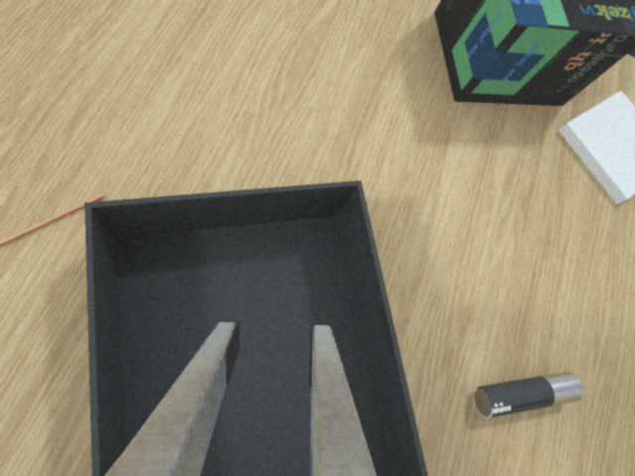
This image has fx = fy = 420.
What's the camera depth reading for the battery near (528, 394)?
10in
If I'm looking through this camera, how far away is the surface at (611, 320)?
11.9in
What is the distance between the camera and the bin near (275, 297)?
10.1in
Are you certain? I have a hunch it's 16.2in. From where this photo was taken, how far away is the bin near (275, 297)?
10.1in
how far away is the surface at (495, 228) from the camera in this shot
12.1in
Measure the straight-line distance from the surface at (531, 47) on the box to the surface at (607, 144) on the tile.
4.8in
